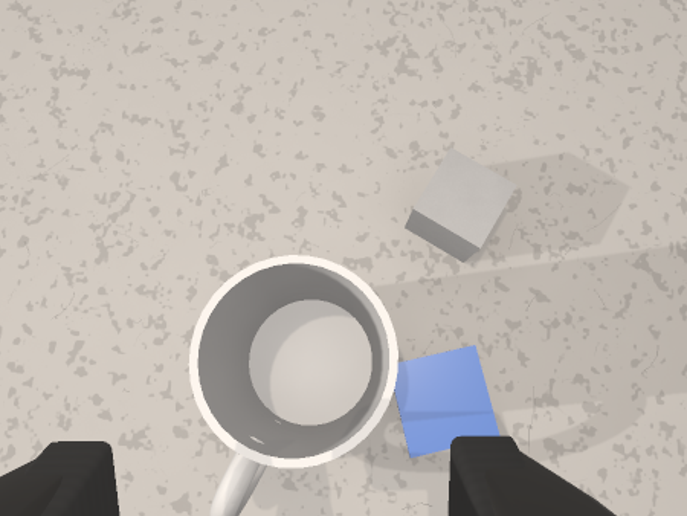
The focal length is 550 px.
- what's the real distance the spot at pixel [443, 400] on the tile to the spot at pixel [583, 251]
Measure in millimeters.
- The spot at pixel [443, 400] on the tile and the spot at pixel [583, 251] are 117 mm apart.
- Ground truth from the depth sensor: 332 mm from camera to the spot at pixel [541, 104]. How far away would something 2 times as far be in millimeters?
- It works out to 664 mm.
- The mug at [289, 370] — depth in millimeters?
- The scene depth at the mug at [289, 370] is 297 mm.
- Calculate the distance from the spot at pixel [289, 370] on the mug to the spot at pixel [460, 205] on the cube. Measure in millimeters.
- A straight line from the spot at pixel [289, 370] on the mug to the spot at pixel [460, 205] on the cube would be 125 mm long.
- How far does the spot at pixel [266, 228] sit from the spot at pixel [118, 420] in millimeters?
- The vector from the spot at pixel [118, 420] to the spot at pixel [266, 228] has a length of 129 mm.
